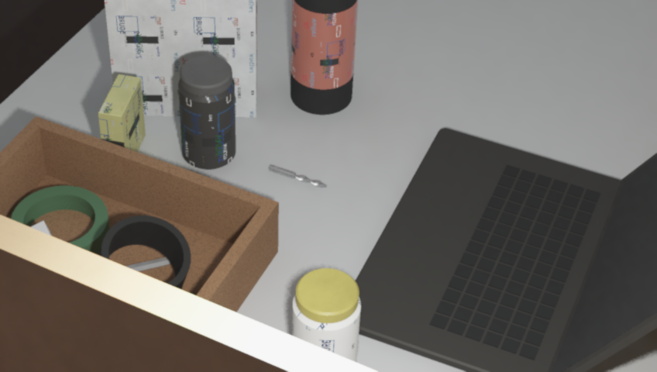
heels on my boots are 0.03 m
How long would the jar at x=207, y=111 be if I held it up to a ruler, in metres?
0.13
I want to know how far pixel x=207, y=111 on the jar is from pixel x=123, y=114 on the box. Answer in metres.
0.09
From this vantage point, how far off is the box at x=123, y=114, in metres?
1.44
